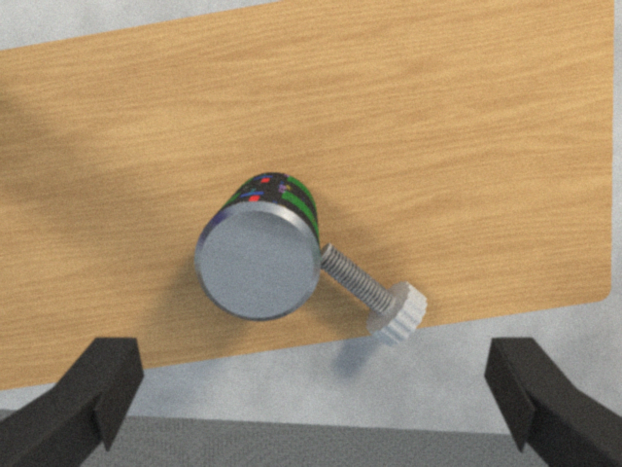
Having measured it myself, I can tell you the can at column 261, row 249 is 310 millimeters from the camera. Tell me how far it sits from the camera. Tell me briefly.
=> The can at column 261, row 249 has a depth from the camera of 310 millimeters.
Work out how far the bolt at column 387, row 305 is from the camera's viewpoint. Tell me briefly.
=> The range from the camera to the bolt at column 387, row 305 is 453 millimeters.
